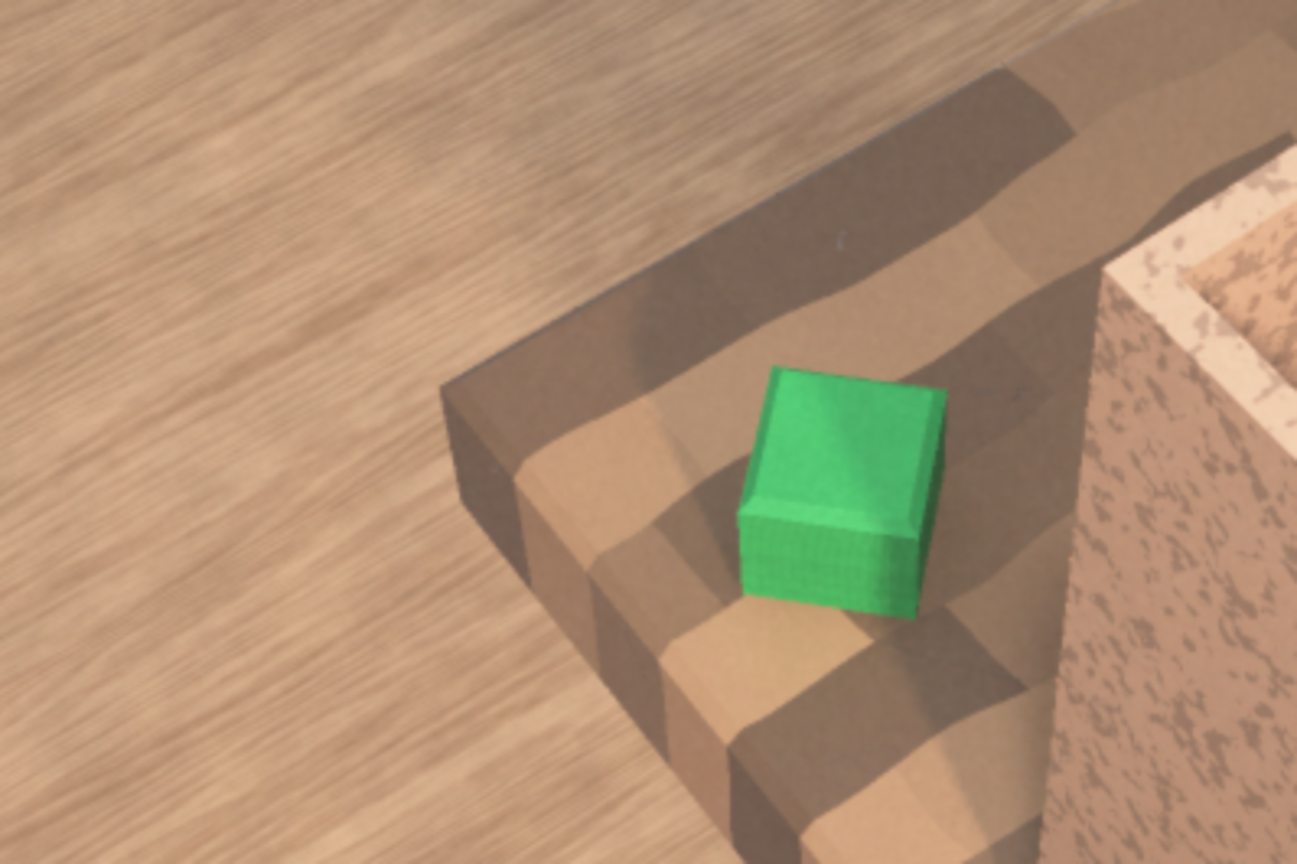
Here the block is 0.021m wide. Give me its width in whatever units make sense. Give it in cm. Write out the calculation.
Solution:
Physical span ≈ 2.1 cm (as stated)
There's nothing to calculate: the width is 2.1 cm.
